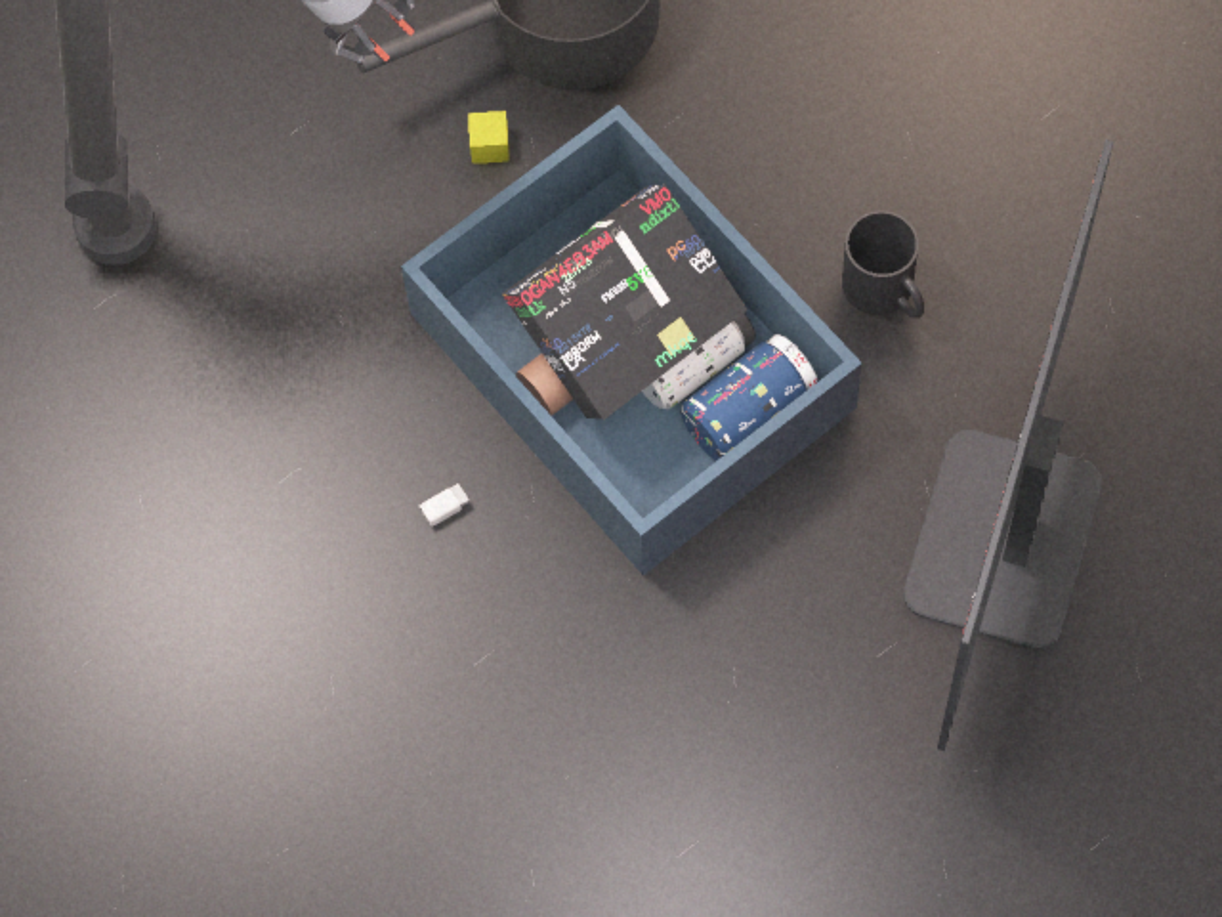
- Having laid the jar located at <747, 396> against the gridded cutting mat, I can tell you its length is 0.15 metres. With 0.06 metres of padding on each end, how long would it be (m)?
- That would be 0.27 metres.
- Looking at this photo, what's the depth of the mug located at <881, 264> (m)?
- 3.71 metres.
